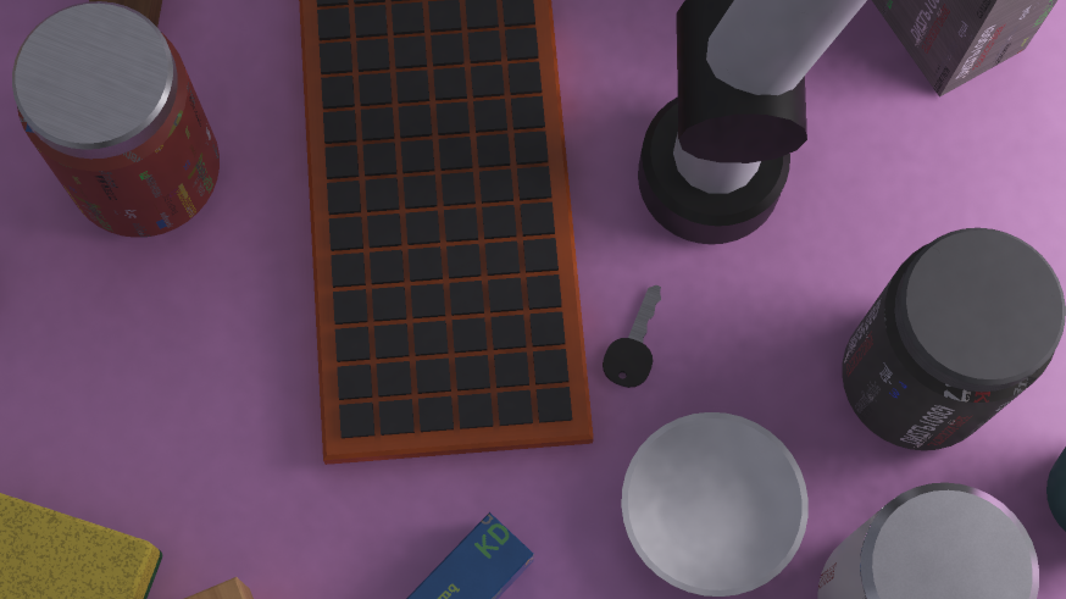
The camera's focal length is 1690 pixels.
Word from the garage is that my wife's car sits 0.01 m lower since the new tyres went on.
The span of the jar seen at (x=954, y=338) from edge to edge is 0.07 m.
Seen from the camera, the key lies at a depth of 0.83 m.
